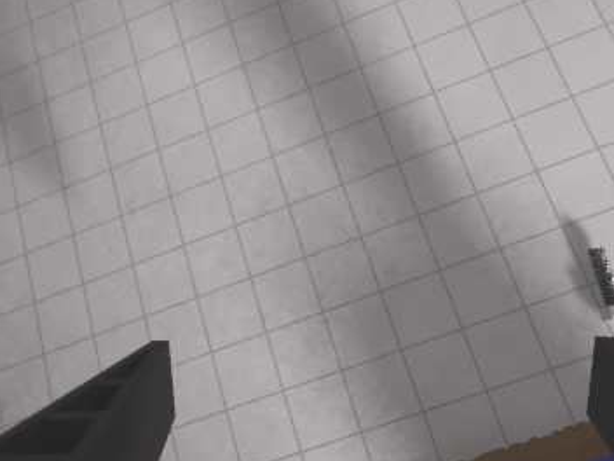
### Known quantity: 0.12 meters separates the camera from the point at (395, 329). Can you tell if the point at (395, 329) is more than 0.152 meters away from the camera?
No.

